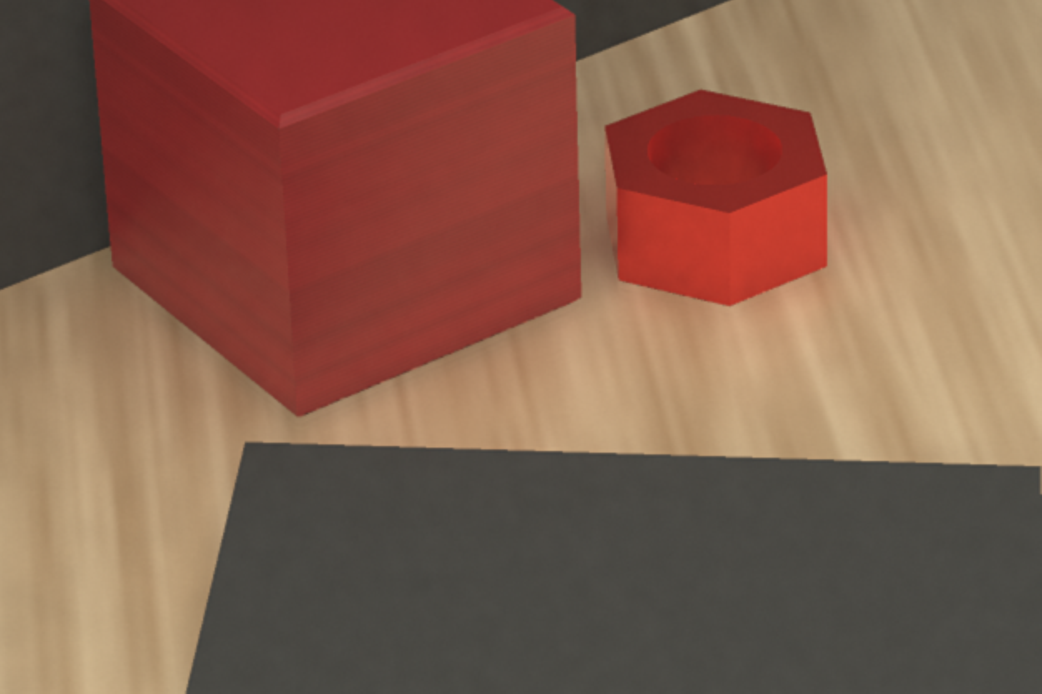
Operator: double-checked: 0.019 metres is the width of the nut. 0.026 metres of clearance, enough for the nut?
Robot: yes
